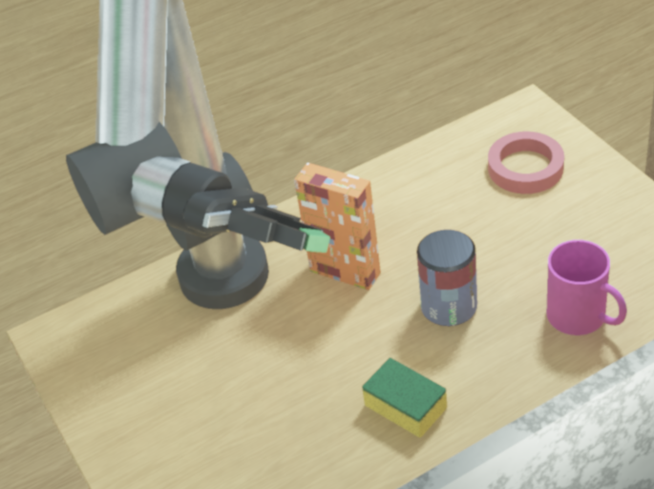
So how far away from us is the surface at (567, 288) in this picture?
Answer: 1.433 metres
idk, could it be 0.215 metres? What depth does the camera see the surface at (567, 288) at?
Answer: 1.433 metres
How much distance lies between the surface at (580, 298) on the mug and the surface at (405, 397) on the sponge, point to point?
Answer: 0.248 metres
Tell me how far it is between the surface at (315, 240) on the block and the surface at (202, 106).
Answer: 0.307 metres
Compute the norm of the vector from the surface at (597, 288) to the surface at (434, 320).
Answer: 0.214 metres
